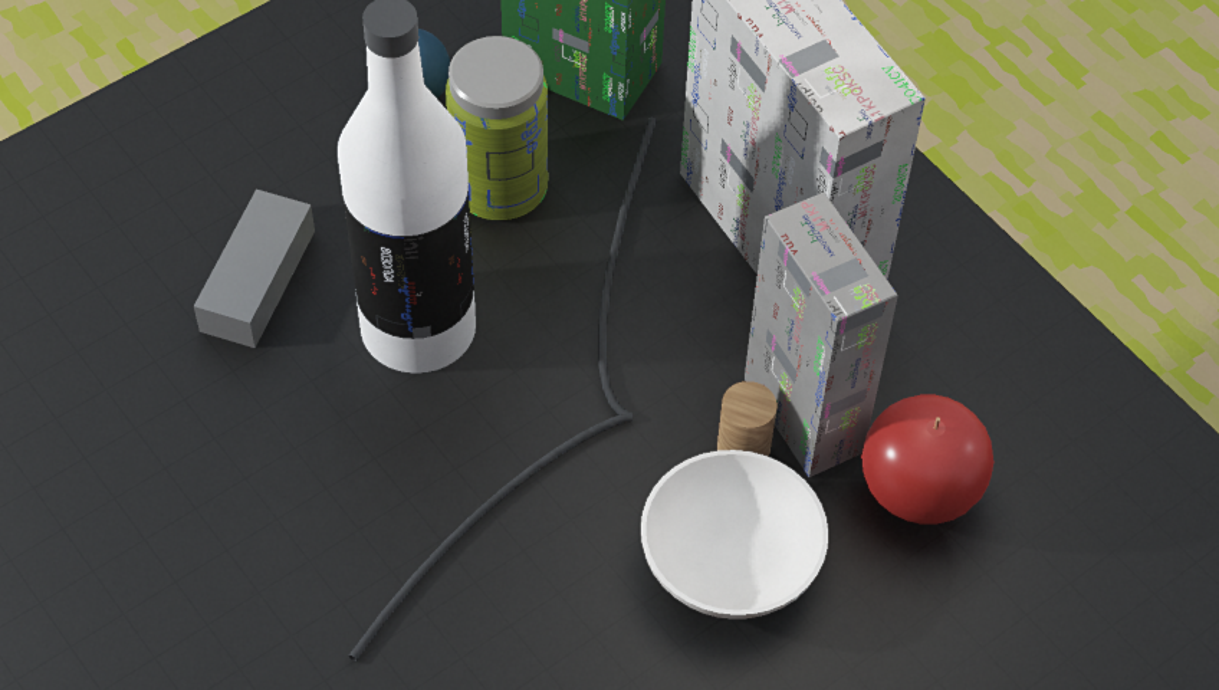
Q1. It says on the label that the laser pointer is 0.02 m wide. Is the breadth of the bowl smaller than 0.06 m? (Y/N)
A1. N.

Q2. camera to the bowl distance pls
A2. 1.4 m.

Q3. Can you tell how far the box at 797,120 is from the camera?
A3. 1.36 m.

